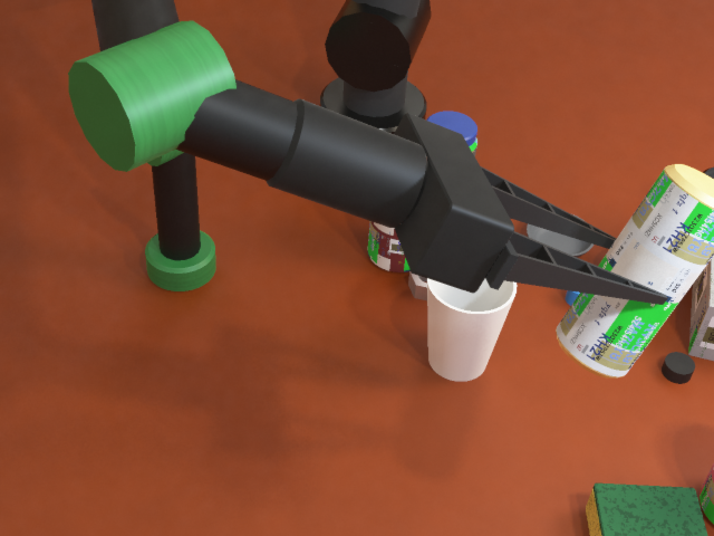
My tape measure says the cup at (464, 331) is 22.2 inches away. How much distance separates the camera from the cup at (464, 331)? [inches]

22.2

